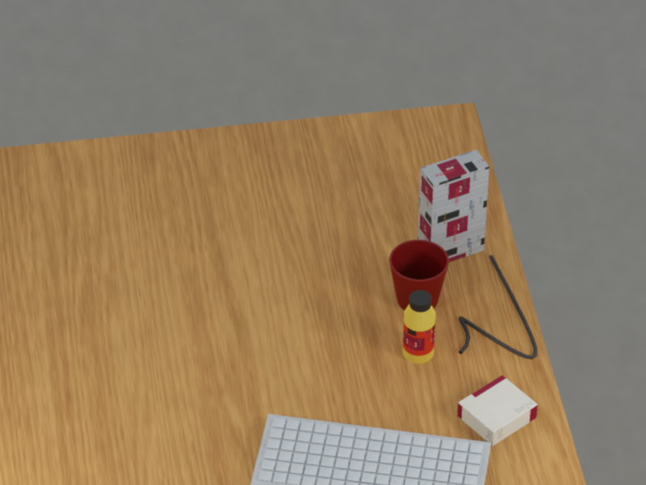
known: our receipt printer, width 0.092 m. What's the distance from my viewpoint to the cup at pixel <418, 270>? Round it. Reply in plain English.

The camera is 3.8 m from the cup at pixel <418, 270>.

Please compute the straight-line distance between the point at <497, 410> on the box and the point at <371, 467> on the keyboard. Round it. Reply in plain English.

That's roughly 0.2 m.

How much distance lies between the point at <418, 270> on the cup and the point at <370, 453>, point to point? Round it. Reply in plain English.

0.3 m or so.

